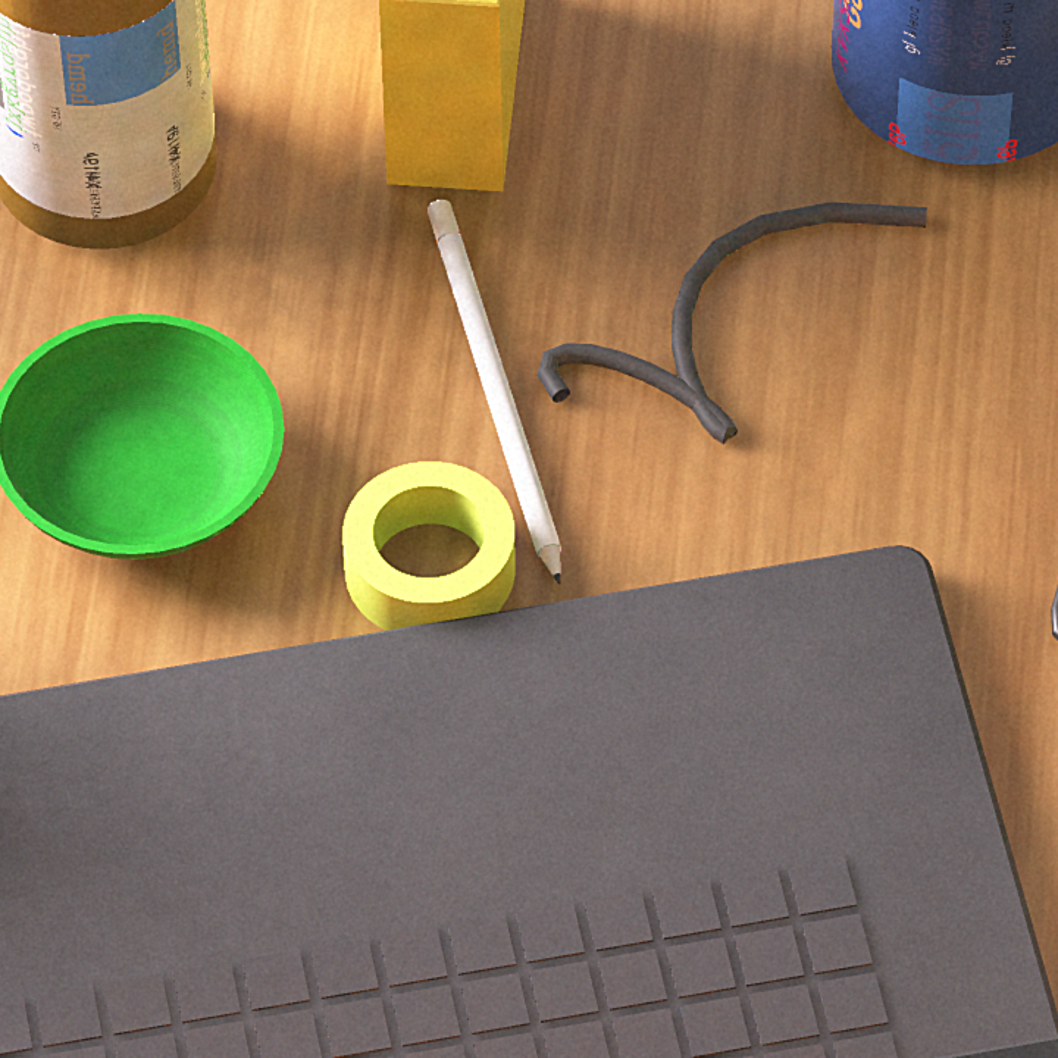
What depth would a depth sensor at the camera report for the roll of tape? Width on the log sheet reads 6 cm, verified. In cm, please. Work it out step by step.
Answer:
Physical size ≈ 6.0 cm (as stated)
Endpoints: (345, 555), (513, 527)
Size in the image = √((513 - 345)² + (555 - 527)²) = 170 px
Focal length ≈ 6500 px
Distance from the camera = focal length · physical size / size in the image = 6500 · 6.0 / 170 = 229.4 cm
